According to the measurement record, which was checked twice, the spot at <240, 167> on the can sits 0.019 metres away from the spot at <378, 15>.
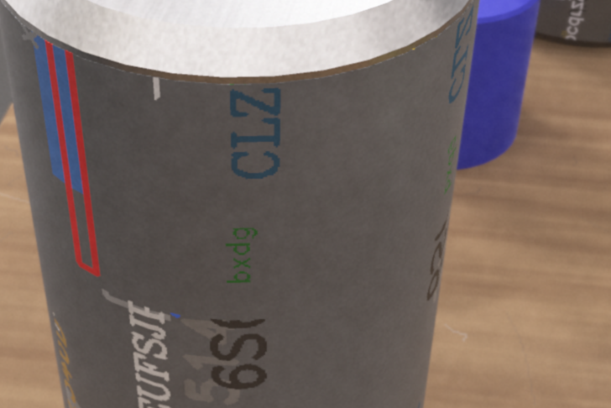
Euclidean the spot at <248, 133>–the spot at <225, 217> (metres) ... 0.01
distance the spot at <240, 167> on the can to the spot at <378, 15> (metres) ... 0.019
